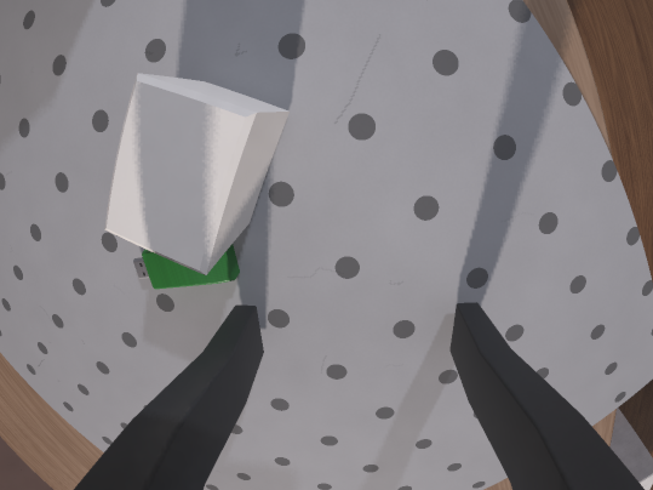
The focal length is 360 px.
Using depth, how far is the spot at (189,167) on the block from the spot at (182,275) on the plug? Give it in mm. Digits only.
59

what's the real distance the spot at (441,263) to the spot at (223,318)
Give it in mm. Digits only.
83

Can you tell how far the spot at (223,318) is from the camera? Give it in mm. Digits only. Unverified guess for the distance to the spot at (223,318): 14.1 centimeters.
131

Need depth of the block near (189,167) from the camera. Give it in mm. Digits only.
69

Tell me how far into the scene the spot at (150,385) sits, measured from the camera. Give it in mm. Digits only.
150

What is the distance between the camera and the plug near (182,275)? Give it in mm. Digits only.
117

